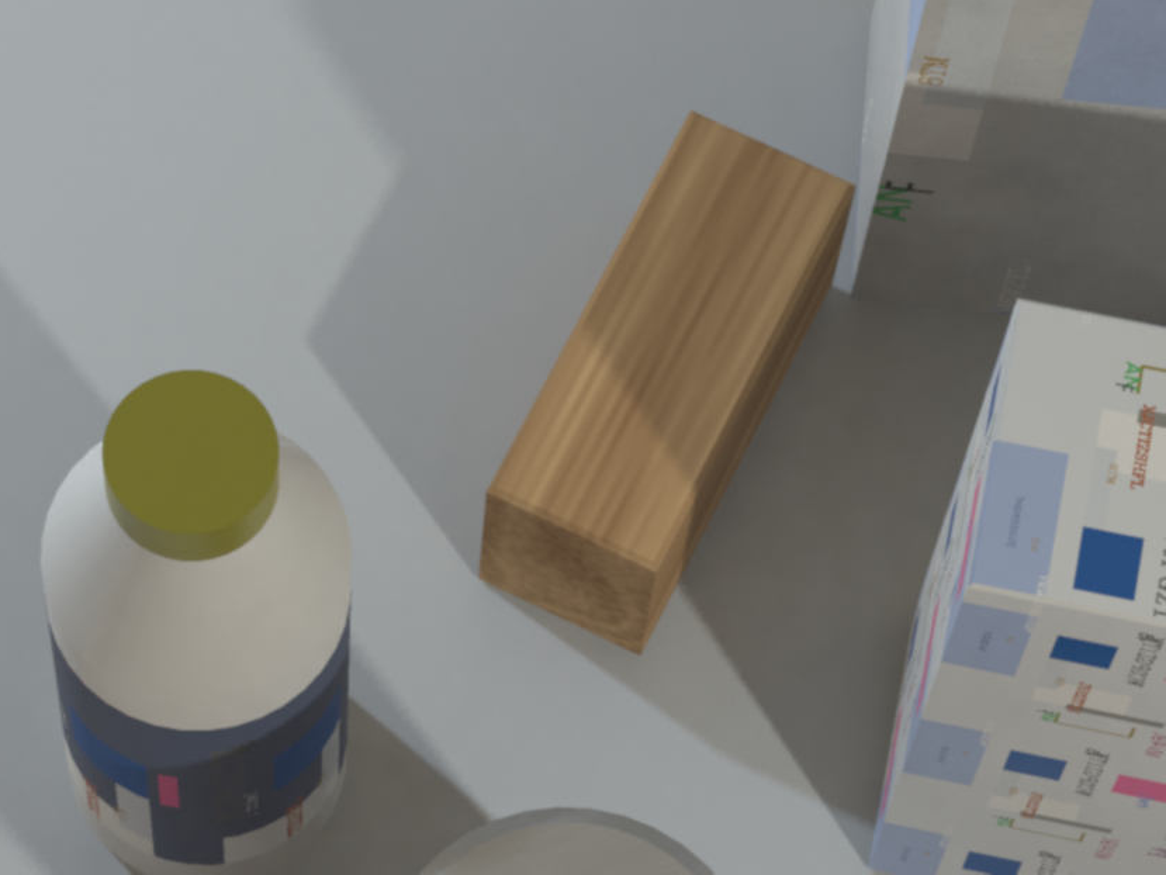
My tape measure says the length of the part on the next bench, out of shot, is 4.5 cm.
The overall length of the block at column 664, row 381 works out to 10.3 cm.
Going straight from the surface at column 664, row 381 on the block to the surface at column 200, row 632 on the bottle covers 14.1 cm.
